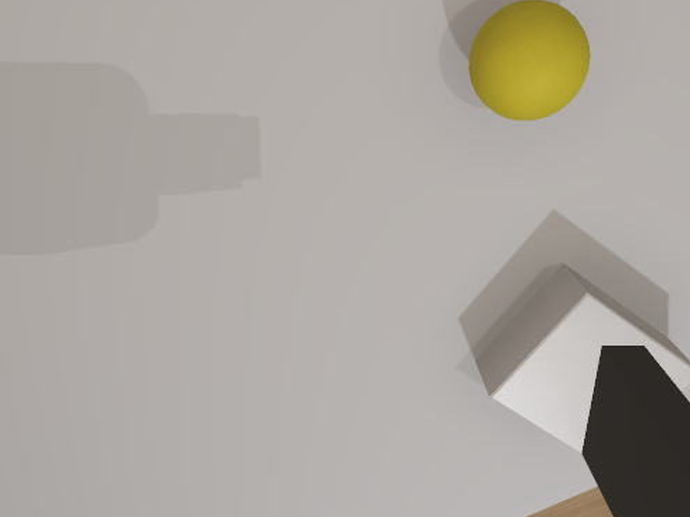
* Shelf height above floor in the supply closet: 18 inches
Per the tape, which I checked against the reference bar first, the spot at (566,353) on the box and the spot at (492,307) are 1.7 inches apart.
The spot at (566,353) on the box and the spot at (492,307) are 1.7 inches apart.
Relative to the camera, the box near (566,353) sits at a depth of 12.3 inches.
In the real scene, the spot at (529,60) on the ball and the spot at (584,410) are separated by 6.6 inches, point to point.
